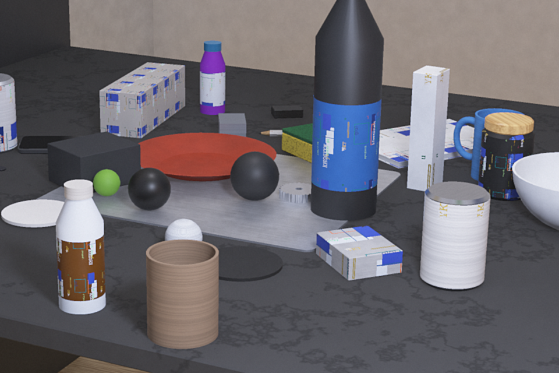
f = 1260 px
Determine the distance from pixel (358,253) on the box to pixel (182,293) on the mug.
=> 0.28 m
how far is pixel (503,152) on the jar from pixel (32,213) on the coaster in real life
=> 0.63 m
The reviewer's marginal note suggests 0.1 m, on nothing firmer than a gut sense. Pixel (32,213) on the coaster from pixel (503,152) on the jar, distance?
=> 0.63 m
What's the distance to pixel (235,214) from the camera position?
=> 1.66 m
